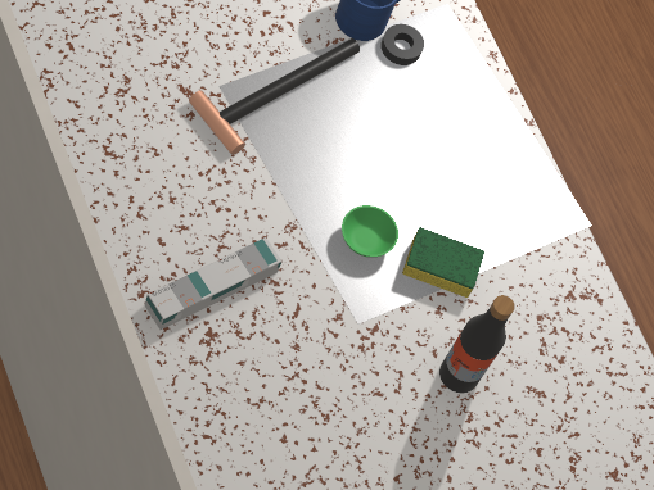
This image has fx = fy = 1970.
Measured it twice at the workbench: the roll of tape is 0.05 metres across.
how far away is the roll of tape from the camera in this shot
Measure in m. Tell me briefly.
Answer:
The camera is 2.46 metres from the roll of tape.
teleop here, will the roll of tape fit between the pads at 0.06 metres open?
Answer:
yes
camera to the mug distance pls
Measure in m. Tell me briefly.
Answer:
That's 2.51 metres.
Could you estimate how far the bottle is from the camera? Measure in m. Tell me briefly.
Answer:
2.17 metres.
